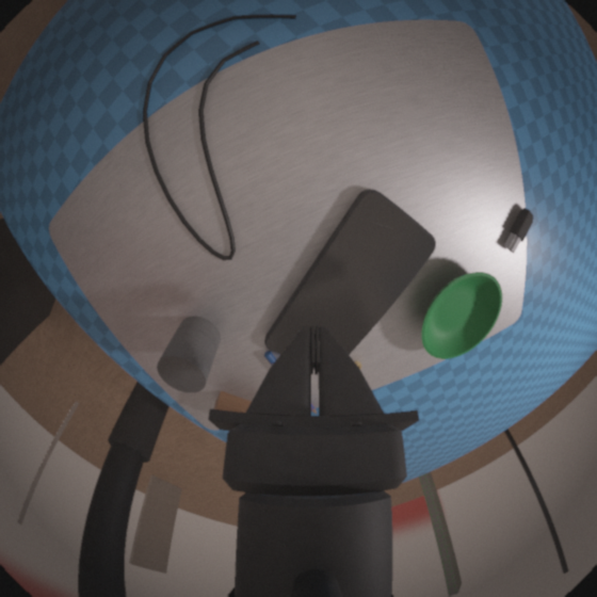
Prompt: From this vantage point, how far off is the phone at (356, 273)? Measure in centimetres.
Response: About 17.6 cm

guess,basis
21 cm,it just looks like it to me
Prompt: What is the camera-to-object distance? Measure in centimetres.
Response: About 17.6 cm

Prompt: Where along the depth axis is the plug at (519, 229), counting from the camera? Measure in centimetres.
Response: About 15.3 cm

